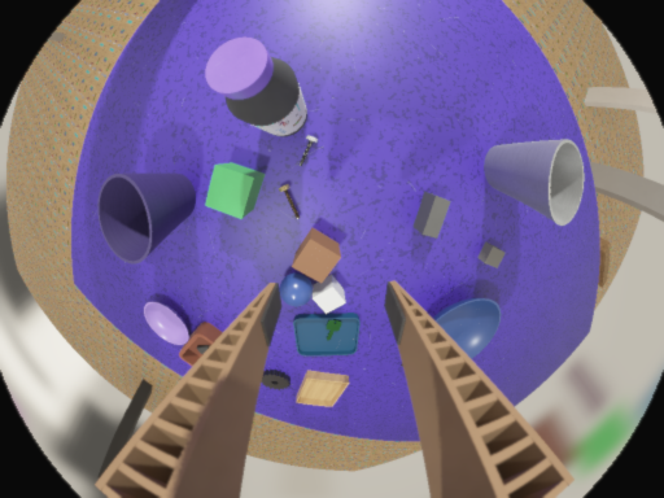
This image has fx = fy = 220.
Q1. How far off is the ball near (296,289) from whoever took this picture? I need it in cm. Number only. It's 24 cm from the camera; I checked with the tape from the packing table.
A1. 24

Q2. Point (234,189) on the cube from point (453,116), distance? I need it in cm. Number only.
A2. 25.8

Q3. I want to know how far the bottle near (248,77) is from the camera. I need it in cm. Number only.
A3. 7.1

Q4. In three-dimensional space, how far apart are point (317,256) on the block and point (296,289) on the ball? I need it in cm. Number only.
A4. 4.8

